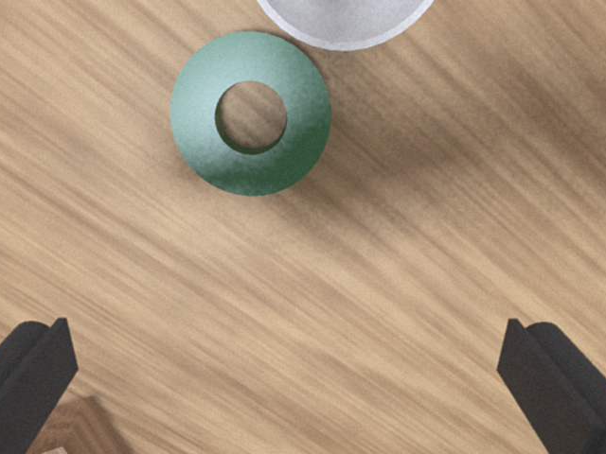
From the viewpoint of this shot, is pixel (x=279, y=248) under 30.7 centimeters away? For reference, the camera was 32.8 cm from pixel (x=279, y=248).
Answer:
no
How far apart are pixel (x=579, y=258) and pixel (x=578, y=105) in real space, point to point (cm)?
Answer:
I get 11.5 centimeters.
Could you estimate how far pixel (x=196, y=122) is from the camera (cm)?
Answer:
The depth is 26.9 centimeters.
